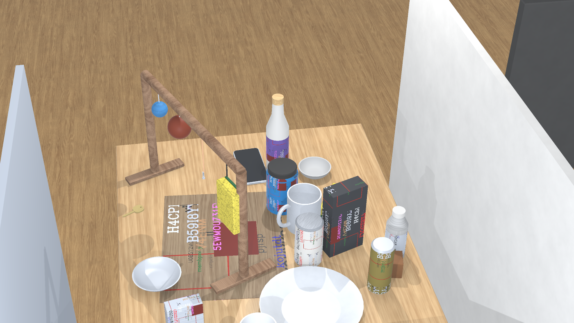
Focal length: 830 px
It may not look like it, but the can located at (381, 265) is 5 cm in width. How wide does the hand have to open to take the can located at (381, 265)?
5 cm

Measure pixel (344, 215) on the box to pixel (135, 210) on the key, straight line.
52 cm

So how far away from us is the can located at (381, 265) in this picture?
175 cm

